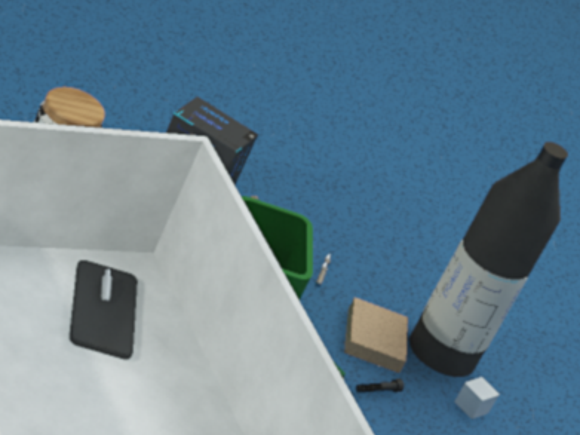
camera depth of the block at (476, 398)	232cm
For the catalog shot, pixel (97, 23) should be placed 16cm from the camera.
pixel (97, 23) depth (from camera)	272cm
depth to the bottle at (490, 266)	230cm
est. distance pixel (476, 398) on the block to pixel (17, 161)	60cm
